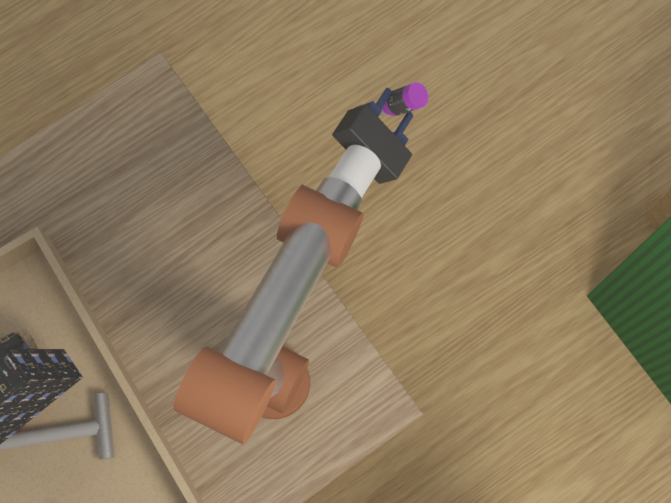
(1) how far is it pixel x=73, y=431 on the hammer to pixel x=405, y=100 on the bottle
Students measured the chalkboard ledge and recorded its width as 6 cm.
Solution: approximately 79 cm
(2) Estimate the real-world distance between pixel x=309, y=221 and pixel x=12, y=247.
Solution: approximately 57 cm
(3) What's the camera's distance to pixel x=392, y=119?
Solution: approximately 267 cm
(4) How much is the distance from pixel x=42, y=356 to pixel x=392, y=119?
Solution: approximately 120 cm
